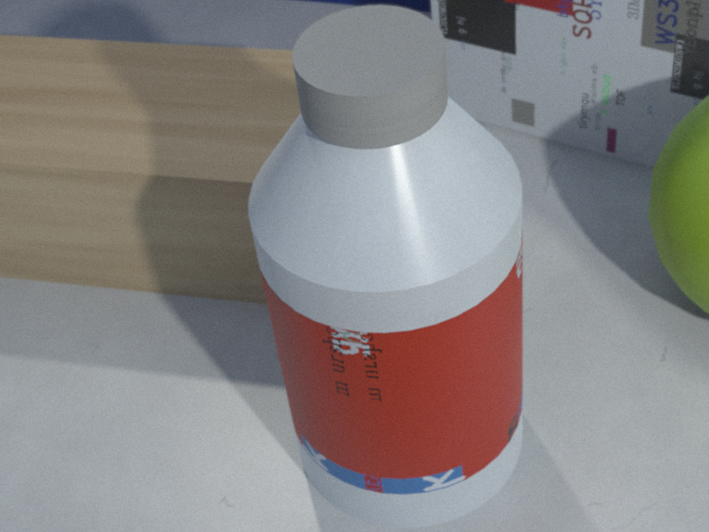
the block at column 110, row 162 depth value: 347 millimetres.
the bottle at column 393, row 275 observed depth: 250 millimetres.
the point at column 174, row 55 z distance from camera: 380 millimetres.
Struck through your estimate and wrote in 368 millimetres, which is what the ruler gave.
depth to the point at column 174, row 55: 368 millimetres.
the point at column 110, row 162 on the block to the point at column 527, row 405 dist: 128 millimetres.
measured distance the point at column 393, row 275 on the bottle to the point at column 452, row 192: 20 millimetres.
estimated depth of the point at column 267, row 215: 254 millimetres.
